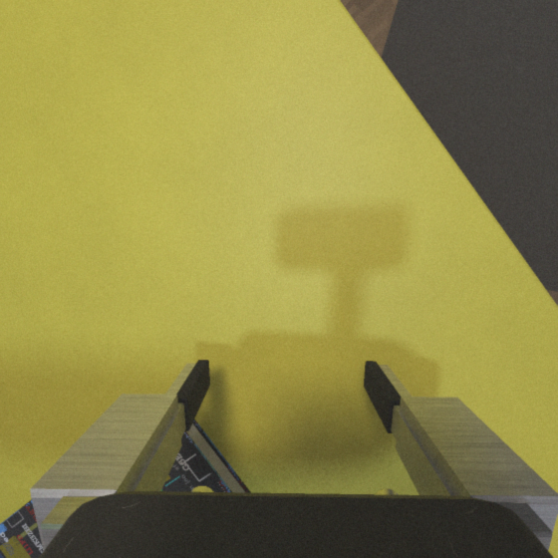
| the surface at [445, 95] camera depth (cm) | 43 |
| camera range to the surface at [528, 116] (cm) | 33 |
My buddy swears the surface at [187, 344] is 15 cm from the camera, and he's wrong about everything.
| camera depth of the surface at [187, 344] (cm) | 14 |
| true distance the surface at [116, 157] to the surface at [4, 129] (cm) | 7 |
